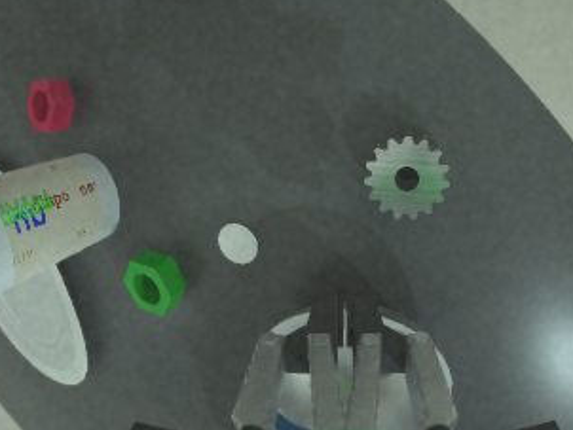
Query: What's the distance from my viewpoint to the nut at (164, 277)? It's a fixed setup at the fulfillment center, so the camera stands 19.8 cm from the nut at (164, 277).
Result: 19.8 cm
